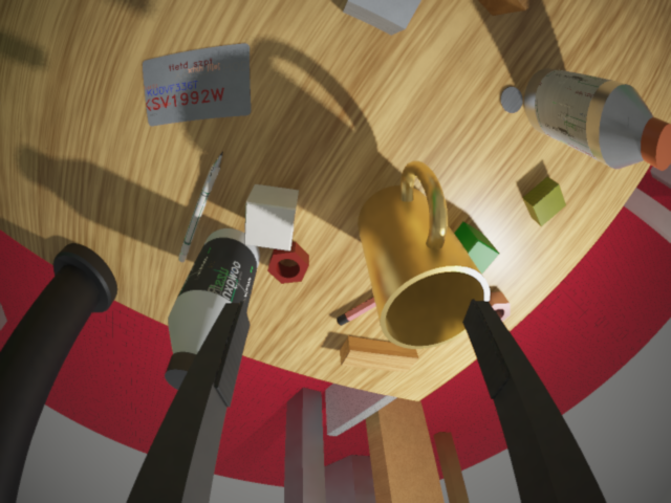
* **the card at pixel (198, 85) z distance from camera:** 17.7 cm.
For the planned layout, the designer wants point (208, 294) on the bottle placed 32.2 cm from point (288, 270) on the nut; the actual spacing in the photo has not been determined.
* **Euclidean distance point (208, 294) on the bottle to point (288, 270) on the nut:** 9.8 cm.
